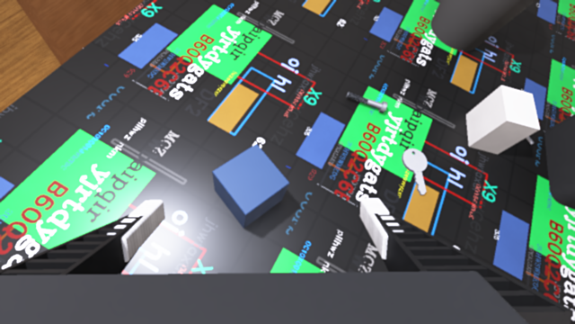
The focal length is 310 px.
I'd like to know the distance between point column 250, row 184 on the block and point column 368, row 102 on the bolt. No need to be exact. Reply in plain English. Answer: Around 6 inches.
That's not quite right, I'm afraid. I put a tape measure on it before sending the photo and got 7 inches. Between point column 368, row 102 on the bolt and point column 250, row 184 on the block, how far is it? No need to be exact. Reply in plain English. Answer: I'll go with the given 7 inches.
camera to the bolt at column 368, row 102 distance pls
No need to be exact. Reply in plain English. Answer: 13 inches.
